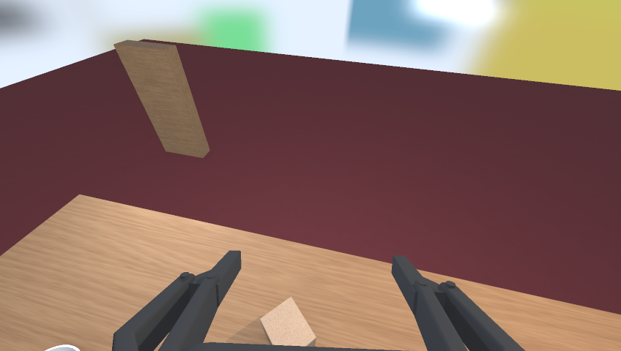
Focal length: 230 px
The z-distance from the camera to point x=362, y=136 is 251.3 centimetres.
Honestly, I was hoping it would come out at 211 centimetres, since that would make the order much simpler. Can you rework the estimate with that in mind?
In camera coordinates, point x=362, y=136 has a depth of 251.3 centimetres.
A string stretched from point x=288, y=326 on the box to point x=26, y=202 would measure 245.5 centimetres.
